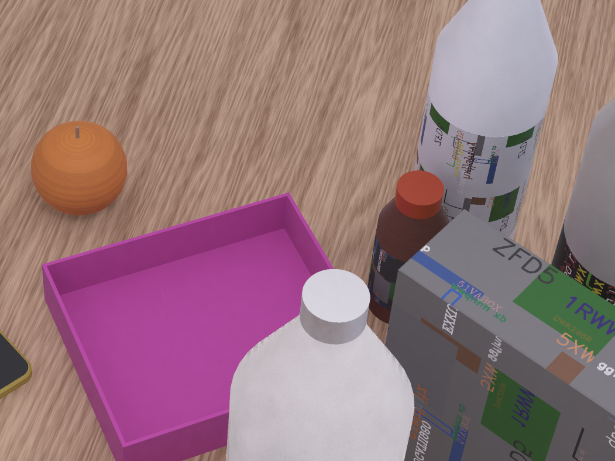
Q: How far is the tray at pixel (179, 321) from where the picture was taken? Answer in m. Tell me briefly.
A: 1.089 m from the camera.
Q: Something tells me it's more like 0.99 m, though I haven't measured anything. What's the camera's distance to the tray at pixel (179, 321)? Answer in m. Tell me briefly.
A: Close to 1.089 m.
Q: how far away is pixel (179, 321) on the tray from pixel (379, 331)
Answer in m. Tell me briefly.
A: Estimated: 0.135 m.
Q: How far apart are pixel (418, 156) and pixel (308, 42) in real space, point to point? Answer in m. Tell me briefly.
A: Looks like 0.237 m.
